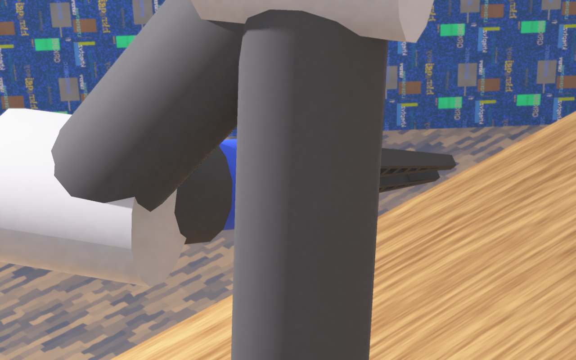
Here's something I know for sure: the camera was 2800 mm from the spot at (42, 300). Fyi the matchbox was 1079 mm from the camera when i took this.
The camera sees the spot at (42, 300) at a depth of 2800 mm.
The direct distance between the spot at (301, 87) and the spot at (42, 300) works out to 2331 mm.
